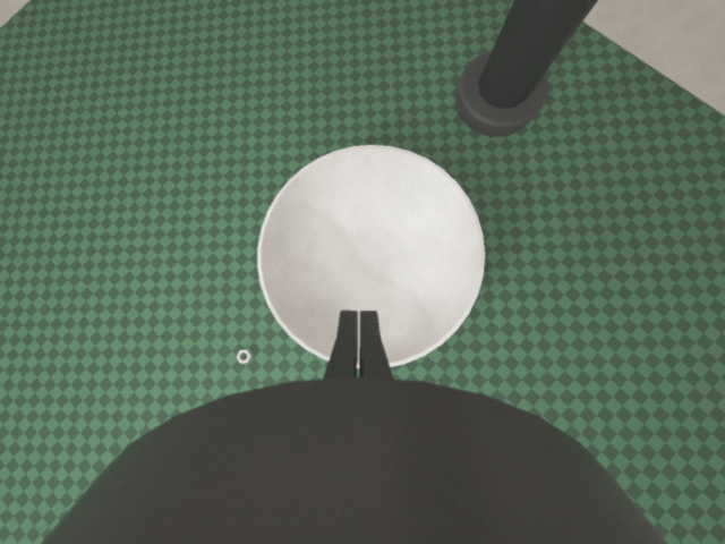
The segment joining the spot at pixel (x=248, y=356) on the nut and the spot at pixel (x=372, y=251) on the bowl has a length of 167 mm.
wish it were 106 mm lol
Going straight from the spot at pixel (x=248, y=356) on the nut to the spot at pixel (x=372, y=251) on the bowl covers 167 mm.
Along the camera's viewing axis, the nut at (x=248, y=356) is 281 mm out.
